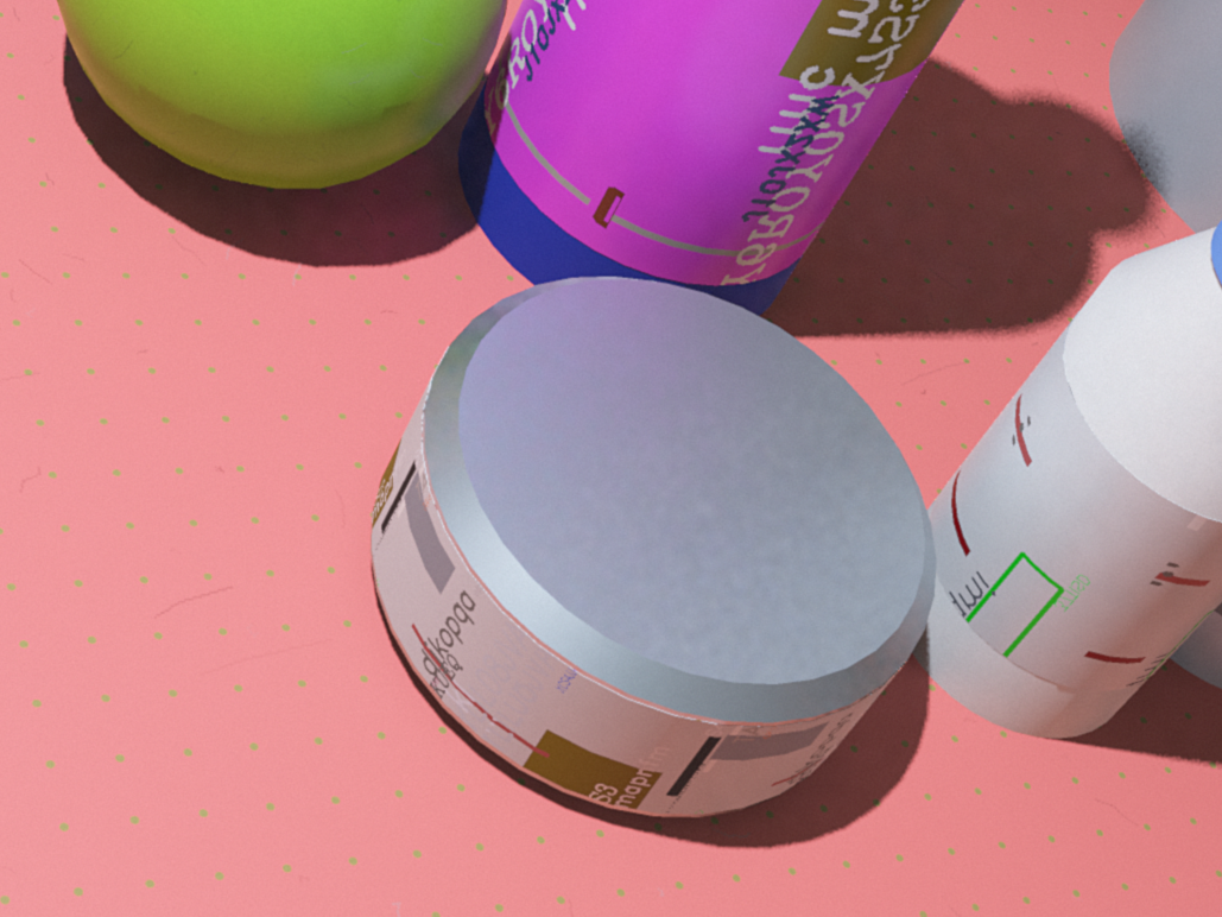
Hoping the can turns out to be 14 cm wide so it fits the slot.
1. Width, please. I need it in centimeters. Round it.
8 cm
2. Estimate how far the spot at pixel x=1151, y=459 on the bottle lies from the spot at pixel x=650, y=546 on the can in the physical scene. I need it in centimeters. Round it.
8 cm
